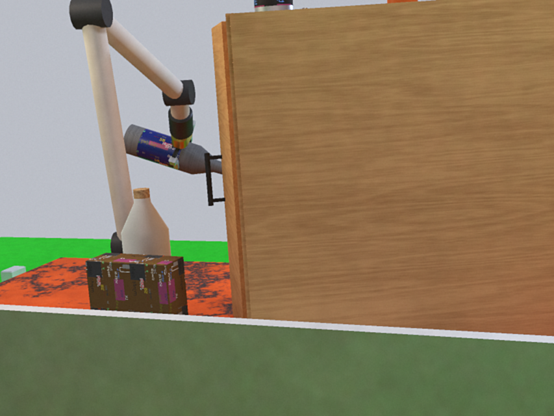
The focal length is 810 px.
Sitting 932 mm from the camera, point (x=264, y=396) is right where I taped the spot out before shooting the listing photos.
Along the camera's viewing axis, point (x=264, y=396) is 932 mm out.
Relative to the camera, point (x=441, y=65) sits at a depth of 1212 mm.
